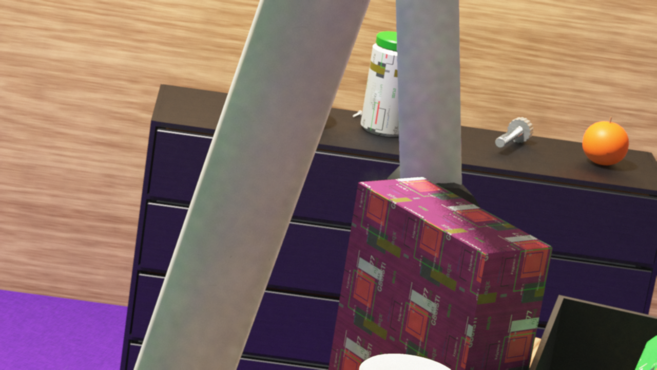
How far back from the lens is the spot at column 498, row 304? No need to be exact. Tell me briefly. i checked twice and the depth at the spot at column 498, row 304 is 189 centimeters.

189 centimeters from the camera.

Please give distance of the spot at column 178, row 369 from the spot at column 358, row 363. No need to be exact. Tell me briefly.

Straight line: 59 centimeters.

